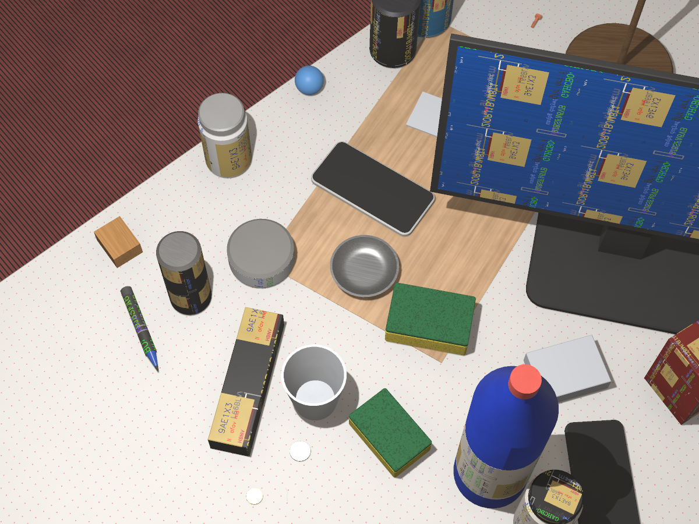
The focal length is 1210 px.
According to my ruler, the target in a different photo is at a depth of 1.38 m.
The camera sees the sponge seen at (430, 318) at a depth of 1.49 m.
